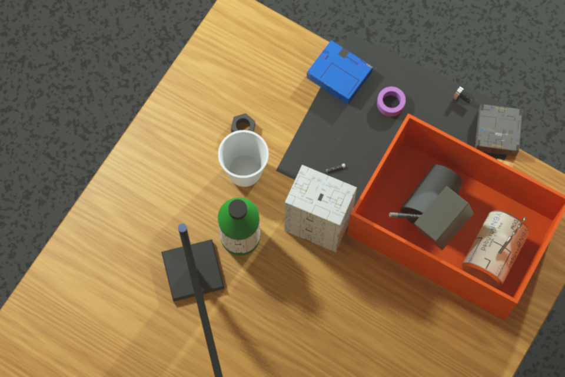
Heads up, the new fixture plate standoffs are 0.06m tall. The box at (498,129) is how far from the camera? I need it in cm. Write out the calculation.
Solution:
Real size ~ 7.5 cm
Edges: (477, 127), (520, 132)
Apparent size = sqrt((520 - 477)**2 + (132 - 127)**2) = 43 px
Focal length ~ 1300 px
Depth = focal length * real size / apparent size = 1300 * 7.5 / 43 = 226.7 cm
